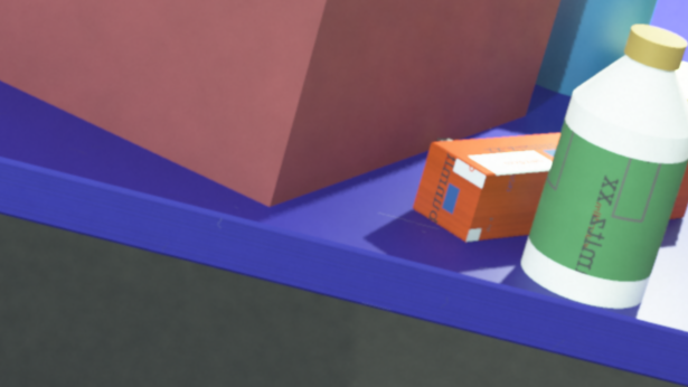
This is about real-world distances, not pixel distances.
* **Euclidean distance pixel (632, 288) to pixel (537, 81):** 0.35 m.
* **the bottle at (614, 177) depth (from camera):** 1.43 m.
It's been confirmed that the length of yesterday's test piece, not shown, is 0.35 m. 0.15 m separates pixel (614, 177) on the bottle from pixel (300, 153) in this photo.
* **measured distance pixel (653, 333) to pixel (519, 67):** 0.25 m.
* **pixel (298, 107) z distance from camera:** 1.32 m.
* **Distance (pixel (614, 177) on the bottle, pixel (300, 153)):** 0.15 m.
